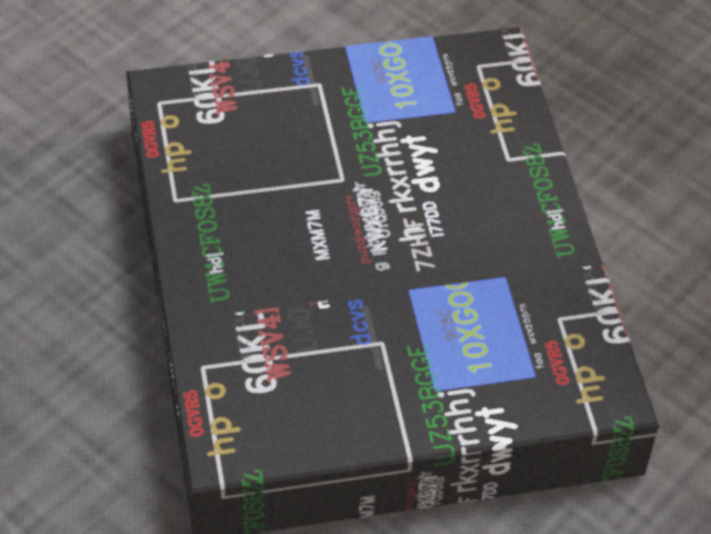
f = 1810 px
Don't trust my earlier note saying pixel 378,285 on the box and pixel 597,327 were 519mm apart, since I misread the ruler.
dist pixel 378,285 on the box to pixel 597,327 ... 57mm
